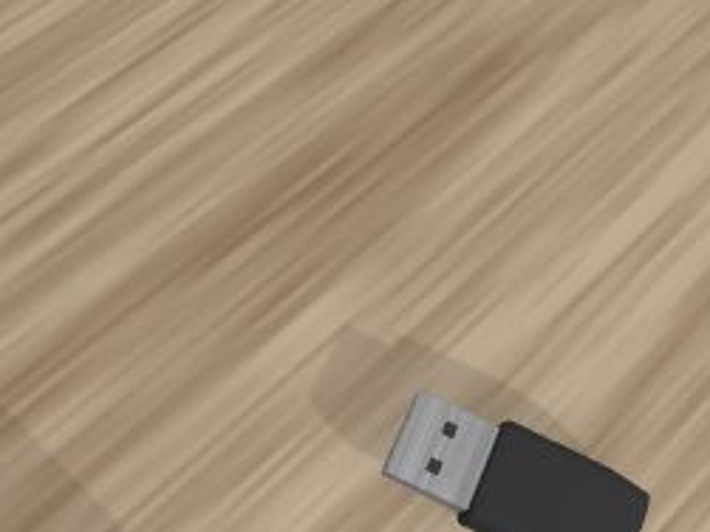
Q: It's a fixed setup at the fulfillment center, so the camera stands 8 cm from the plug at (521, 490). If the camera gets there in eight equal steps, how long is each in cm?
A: 1 cm
